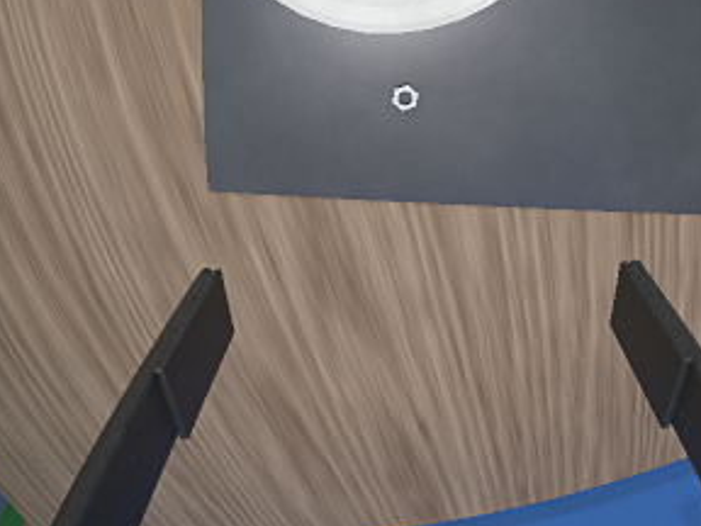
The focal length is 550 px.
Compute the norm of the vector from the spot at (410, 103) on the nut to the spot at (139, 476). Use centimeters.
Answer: 18.4
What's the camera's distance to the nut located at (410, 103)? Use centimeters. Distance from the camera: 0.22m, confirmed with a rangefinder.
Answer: 22
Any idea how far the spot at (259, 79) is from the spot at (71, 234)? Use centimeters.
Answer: 14
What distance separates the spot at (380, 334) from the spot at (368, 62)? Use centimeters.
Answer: 14.2
